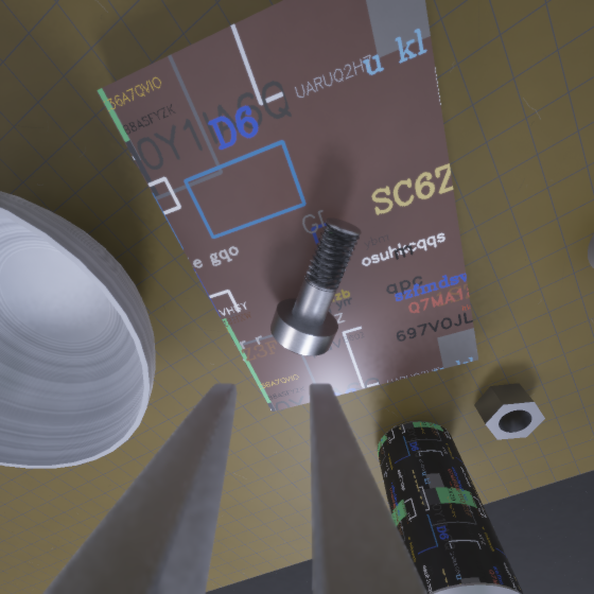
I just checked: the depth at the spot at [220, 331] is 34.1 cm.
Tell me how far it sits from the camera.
34.1 cm
